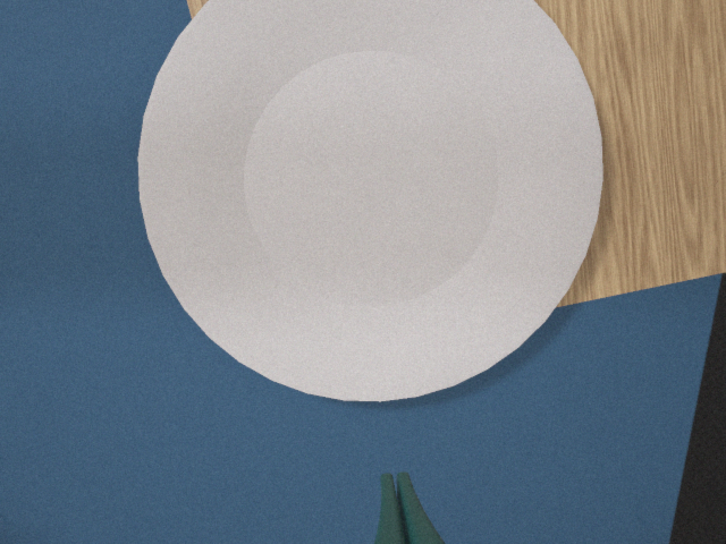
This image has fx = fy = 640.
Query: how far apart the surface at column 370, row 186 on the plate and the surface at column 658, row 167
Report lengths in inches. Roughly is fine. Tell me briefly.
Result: Around 6 inches.
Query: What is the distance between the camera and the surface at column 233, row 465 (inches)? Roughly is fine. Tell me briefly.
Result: I'd estimate 15 inches.
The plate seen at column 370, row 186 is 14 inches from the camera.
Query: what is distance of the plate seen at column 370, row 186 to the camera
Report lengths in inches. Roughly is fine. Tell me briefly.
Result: 14 inches.
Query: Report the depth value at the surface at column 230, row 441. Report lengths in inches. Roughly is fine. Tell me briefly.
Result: 16 inches.
